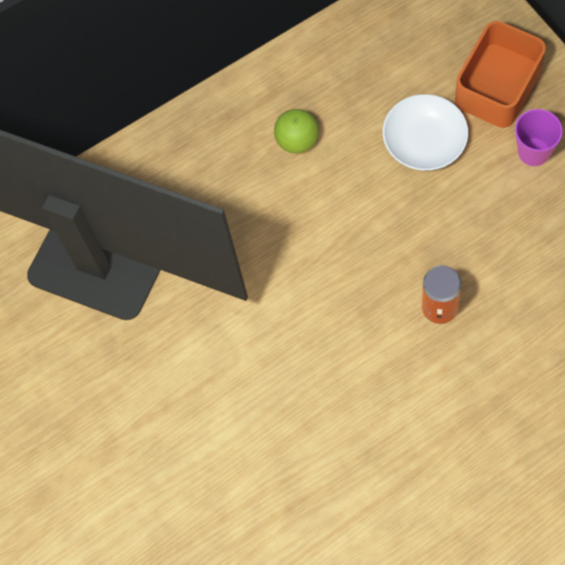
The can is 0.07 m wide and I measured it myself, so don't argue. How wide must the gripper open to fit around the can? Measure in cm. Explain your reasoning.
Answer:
Actual span ≈ 7.0 cm (as stated)
No estimate is needed, so the answer is 7.0 cm.
